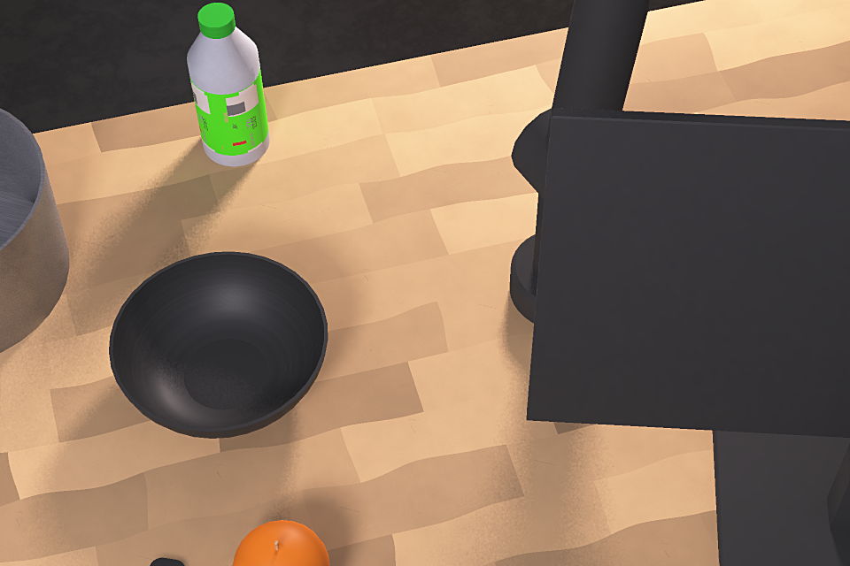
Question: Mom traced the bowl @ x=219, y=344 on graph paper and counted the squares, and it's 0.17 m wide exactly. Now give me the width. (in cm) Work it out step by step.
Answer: Actual size = 17.0 cm (from the question)
Answer: 17.0 cm
